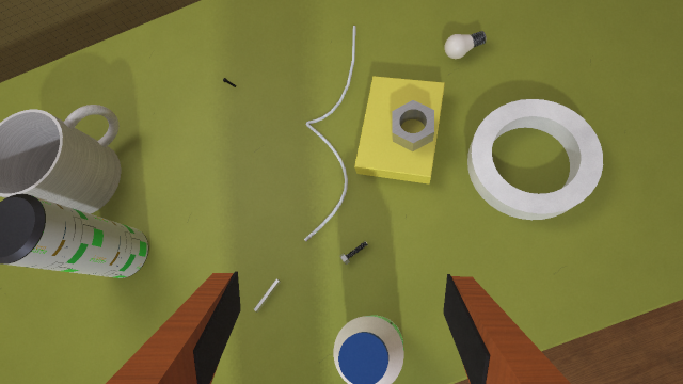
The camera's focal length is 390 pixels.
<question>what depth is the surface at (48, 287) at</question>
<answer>41.8 cm.</answer>
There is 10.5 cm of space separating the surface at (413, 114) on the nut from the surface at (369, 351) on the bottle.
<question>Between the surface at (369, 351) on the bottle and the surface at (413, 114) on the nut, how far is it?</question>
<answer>10.5 cm.</answer>
